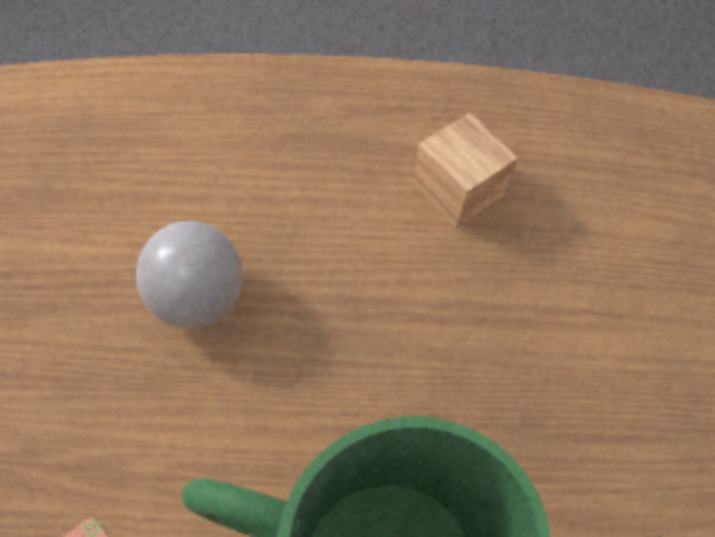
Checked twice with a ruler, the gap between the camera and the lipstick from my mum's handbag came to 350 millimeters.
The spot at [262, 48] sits 1629 millimeters from the camera.
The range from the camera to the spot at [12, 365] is 283 millimeters.
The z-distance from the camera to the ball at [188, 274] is 259 millimeters.
